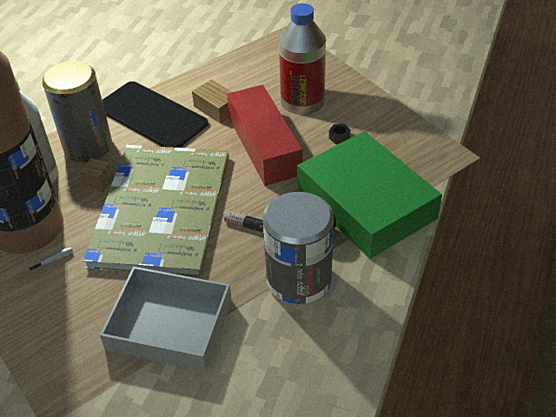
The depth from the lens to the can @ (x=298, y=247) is 0.76 m.
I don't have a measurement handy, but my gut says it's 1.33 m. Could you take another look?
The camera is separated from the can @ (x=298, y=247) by 0.76 m.
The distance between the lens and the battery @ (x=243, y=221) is 0.91 m.
